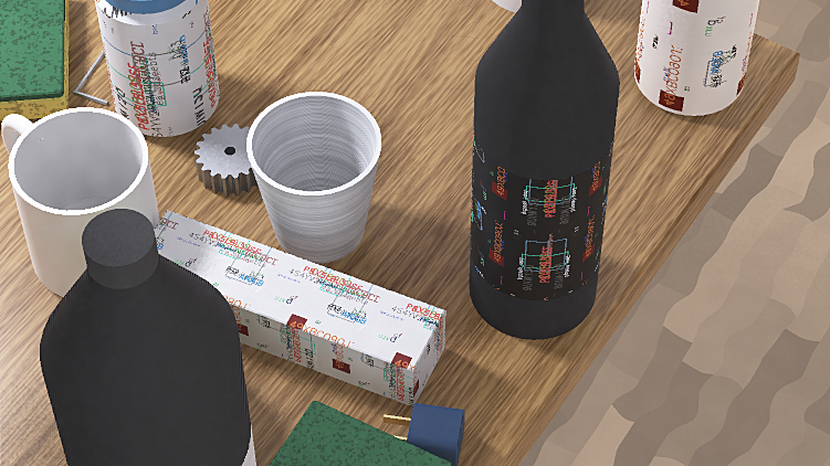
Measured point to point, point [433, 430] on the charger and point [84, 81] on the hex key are 14 inches apart.
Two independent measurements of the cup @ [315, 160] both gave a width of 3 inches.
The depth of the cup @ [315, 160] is 51 inches.
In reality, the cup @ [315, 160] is 3 inches wide.
